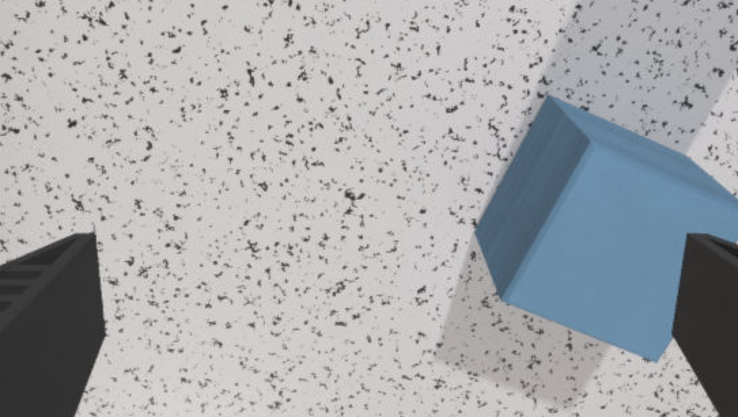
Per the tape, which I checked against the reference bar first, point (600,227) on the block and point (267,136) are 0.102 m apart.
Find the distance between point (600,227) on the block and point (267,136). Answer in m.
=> 0.102 m
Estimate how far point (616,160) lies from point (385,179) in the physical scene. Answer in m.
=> 0.077 m
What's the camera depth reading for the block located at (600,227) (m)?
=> 0.229 m
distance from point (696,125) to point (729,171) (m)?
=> 0.02 m
